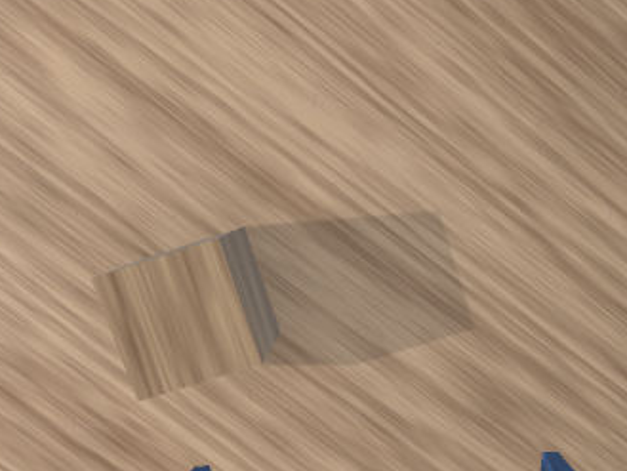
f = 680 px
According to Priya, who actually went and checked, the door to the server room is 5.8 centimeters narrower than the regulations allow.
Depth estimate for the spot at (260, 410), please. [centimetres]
31.8

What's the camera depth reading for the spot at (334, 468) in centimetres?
31.8

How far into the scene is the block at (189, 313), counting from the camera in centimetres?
26.4

